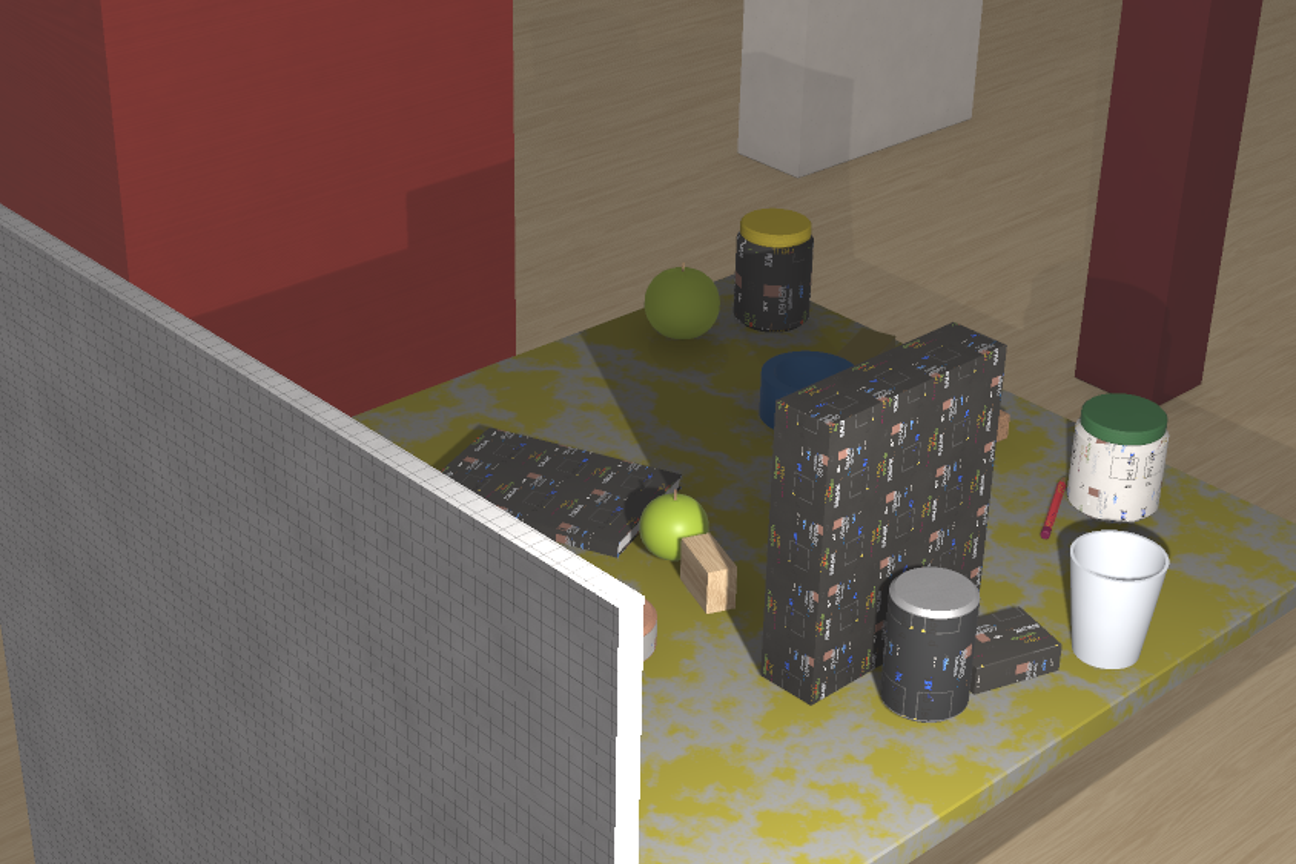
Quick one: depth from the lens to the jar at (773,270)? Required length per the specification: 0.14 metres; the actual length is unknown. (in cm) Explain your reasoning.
Real size ≈ 13.5 cm
Edges: (771, 332), (776, 209)
Size in the image = √((776 − 771)² + (332 − 209)²) = 123 px
Focal length ≈ 2200 px
Depth = focal length × real size ÷ size in the image = 2200 × 13.5 ÷ 123 = 241.5 cm
